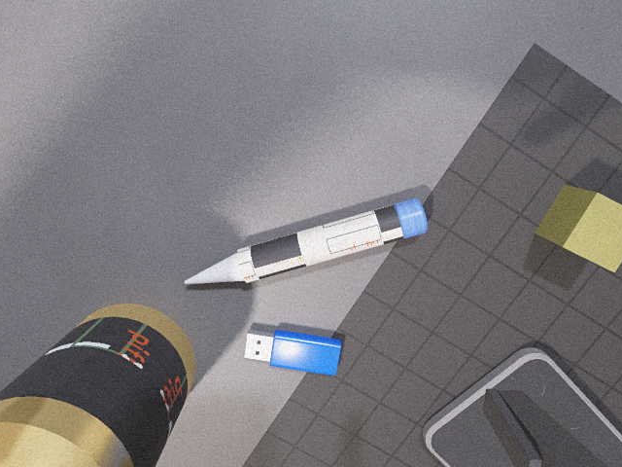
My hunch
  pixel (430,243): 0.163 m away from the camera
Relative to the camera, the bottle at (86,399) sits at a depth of 0.141 m.
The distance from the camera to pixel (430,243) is 0.2 m.
